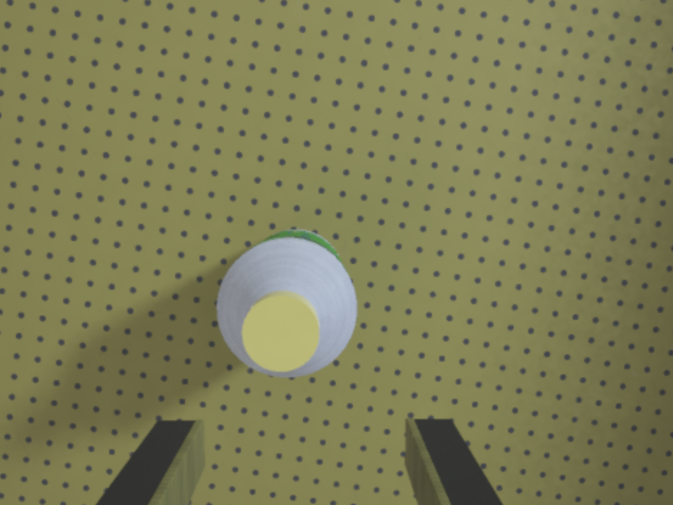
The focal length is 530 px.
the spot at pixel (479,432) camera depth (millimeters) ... 380
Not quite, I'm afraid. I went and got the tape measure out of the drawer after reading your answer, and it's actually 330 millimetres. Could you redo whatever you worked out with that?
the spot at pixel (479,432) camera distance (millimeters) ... 330
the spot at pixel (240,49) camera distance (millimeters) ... 303
